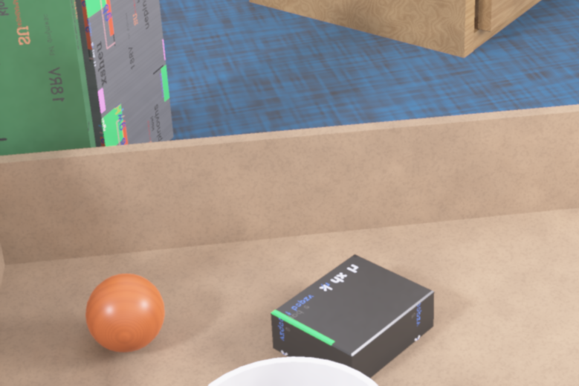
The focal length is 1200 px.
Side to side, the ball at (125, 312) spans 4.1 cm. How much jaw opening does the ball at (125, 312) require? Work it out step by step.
Physical size ≈ 4.1 cm (from the question)
There's nothing to calculate: the width is 4.1 cm.
